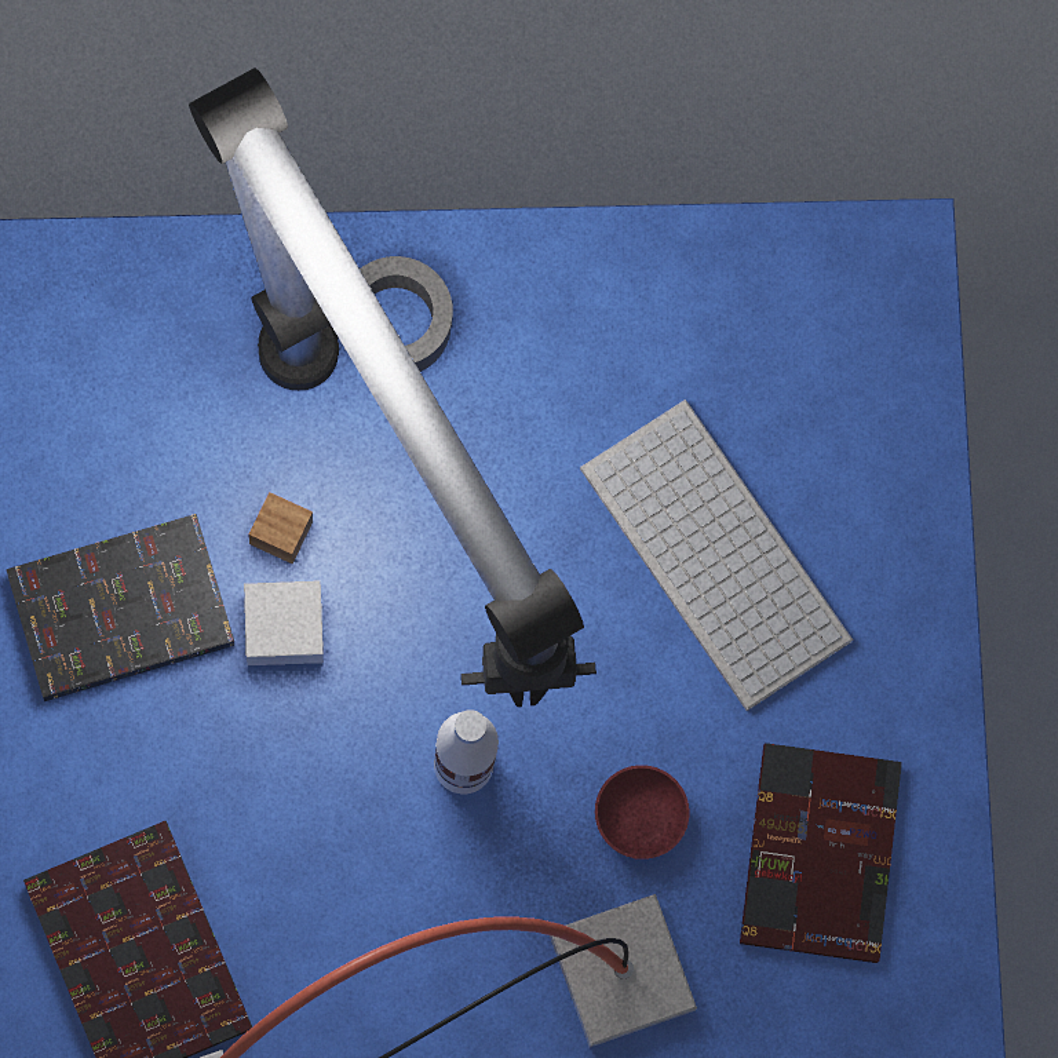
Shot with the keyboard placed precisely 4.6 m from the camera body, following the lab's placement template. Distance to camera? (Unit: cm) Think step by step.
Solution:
Distance from the camera = 460.0 cm (as stated)
No estimate is needed, so the answer is 460.0 cm.
